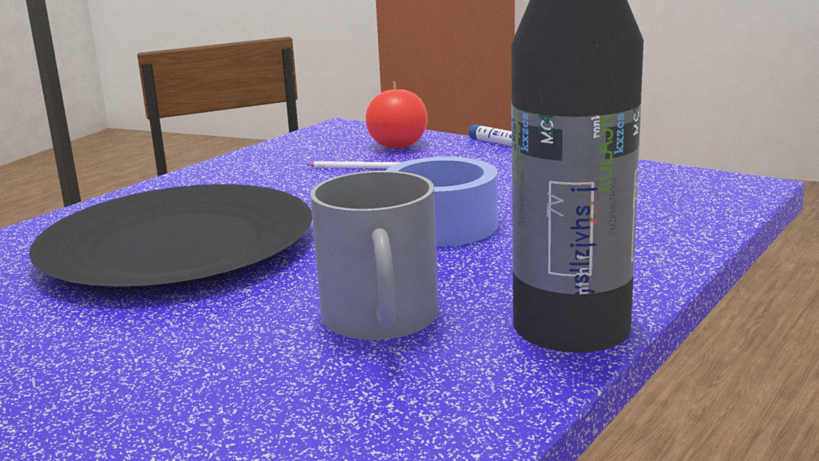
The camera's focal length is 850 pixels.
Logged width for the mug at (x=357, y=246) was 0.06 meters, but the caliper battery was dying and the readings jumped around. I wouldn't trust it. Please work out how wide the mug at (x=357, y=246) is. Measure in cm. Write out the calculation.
Depth ≈ 56.1 cm
Opposite edges: (316, 260), (436, 250)
Span in the image = √((436 - 316)² + (260 - 250)²) = 120 px
Physical span = depth × span in the image / focal length = 56.1 × 120 / 850 = 7.9 cm
